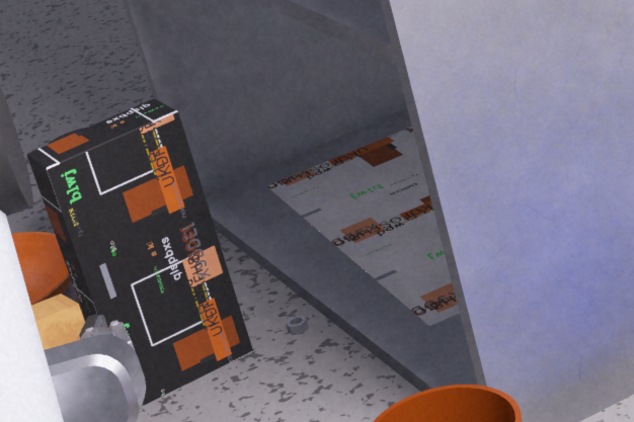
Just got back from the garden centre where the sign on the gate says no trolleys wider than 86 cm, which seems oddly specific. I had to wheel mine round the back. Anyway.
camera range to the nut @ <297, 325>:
115.9 cm.
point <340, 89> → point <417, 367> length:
39.4 cm.
